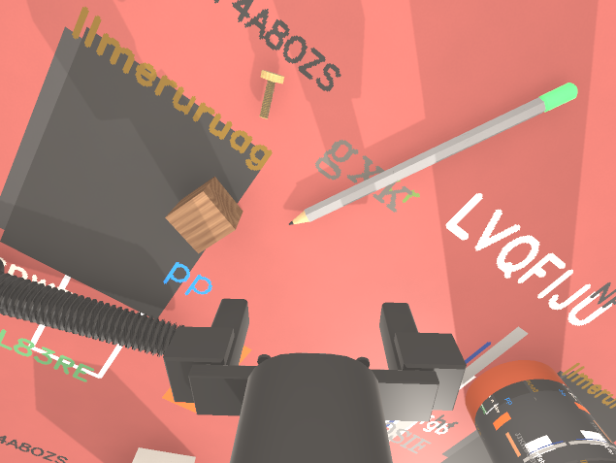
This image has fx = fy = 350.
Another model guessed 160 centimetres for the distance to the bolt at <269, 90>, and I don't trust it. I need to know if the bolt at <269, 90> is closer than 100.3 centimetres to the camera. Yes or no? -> Yes
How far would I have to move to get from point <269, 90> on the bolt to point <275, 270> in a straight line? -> 9.2 centimetres
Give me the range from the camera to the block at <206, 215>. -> 15.3 centimetres
